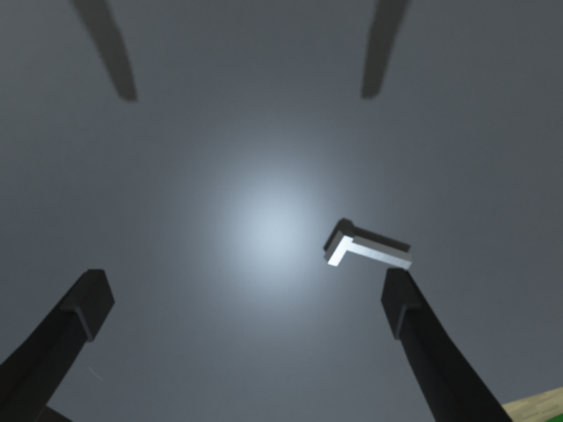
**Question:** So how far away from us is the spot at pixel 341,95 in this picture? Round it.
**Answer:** ~6 inches.

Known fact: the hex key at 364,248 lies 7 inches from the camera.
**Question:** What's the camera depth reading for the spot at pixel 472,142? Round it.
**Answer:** ~6 inches.

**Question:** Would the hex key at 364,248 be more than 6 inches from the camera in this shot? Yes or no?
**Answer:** Yes.

